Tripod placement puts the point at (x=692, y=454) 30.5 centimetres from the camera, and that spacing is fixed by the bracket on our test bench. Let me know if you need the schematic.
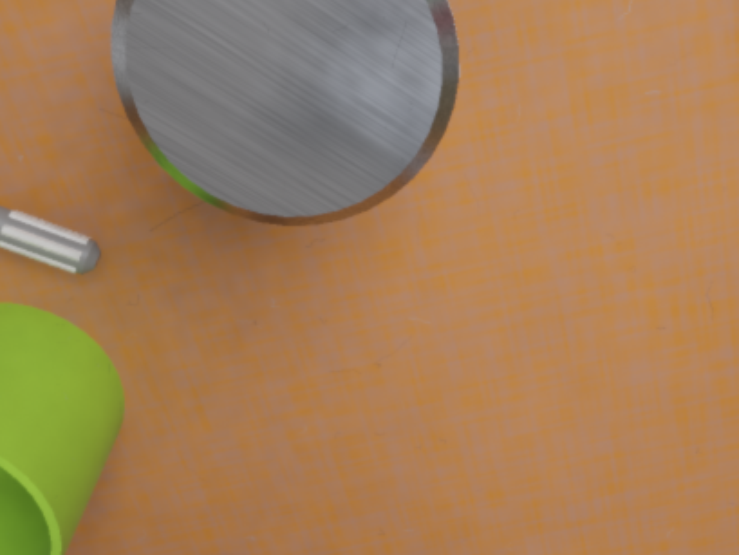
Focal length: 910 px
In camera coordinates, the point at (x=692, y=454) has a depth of 30.5 centimetres.
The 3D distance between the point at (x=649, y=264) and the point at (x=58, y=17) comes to 18 centimetres.
